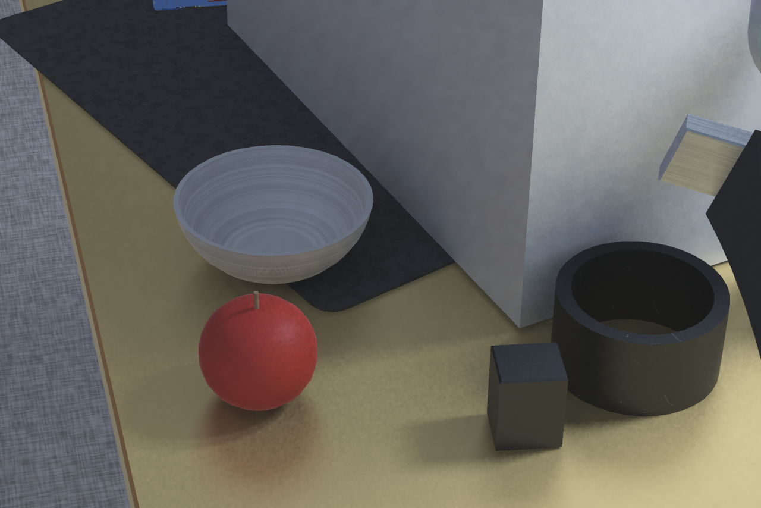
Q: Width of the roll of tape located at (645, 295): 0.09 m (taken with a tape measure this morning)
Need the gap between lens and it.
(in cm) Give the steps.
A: Physical size = 9.0 cm (as stated)
Opposite edges: (552, 320), (724, 336)
Size in pixels = √((724 − 552)² + (336 − 320)²) = 173 px
Focal length ≈ 1800 px
Depth = focal length × physical size / size in pixels = 1800 × 9.0 / 173 = 93.6 cm
